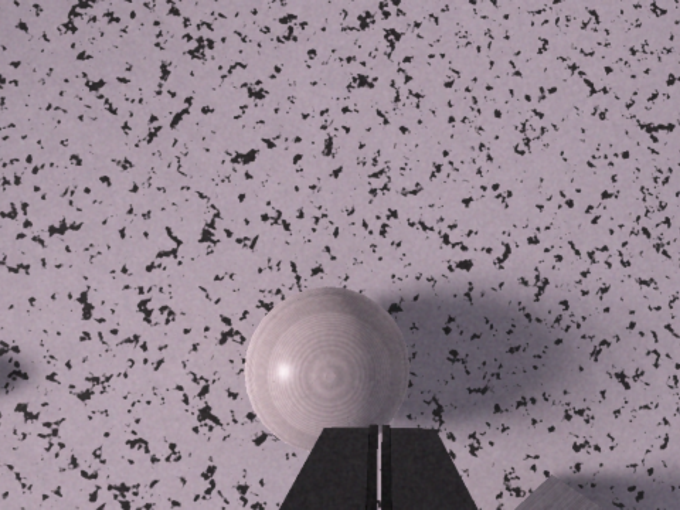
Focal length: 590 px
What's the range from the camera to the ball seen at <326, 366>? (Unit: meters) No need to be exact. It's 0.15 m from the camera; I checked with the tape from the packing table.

0.15

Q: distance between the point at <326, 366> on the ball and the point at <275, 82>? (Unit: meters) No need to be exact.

0.11

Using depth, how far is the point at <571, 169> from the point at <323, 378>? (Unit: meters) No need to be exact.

0.12

